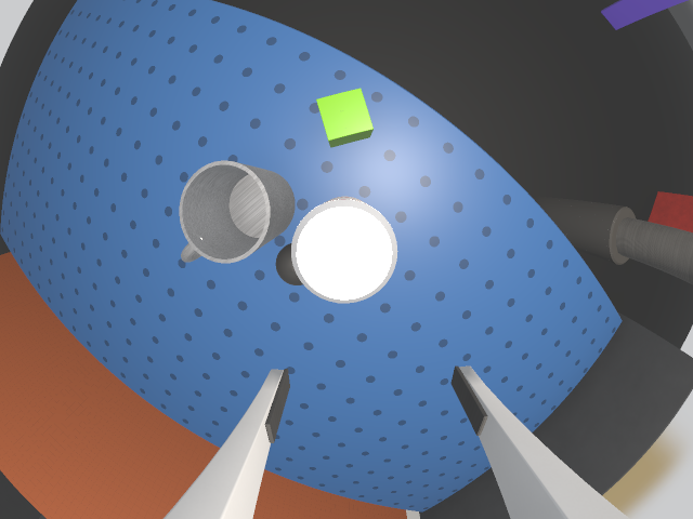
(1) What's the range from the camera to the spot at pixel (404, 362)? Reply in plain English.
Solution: Its depth is about 32.4 cm.
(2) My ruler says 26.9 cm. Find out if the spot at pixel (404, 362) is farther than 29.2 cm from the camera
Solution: no
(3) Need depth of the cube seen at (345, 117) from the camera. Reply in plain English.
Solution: 18.2 cm from the camera.
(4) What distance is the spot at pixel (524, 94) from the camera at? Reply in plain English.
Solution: The depth is 84.2 cm.
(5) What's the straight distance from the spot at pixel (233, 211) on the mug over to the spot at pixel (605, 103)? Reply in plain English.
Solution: Straight line: 173.9 cm.
